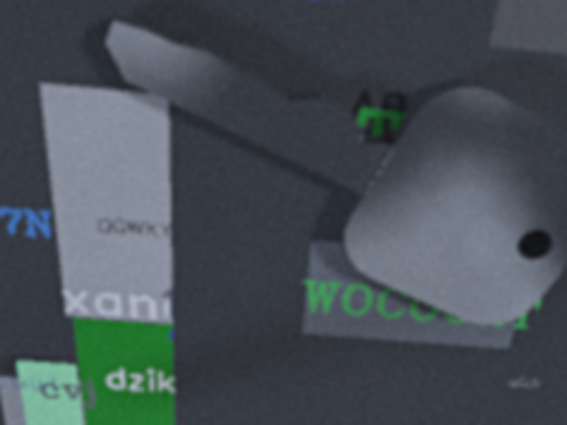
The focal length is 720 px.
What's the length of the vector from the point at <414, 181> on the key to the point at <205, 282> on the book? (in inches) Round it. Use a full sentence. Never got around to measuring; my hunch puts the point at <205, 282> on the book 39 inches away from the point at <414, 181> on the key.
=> As the crow flies, the point at <414, 181> on the key to the point at <205, 282> on the book is 1 inch.
